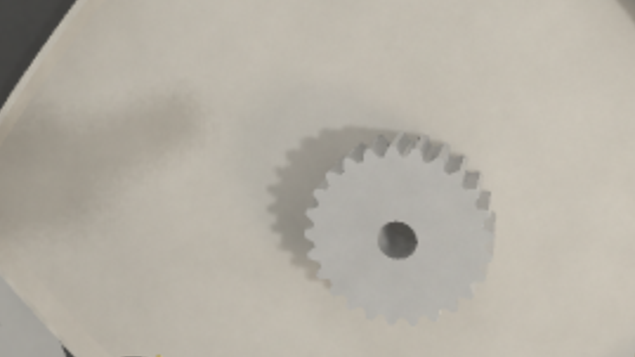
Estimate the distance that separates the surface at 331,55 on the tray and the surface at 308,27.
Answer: 0.5 inches
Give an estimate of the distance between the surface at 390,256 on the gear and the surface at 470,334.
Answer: 1.8 inches
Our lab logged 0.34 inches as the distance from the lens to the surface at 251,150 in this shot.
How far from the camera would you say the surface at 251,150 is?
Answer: About 9.1 inches, going by the photo. Is 0.34 inches a typo?
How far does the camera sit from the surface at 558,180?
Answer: 8.1 inches
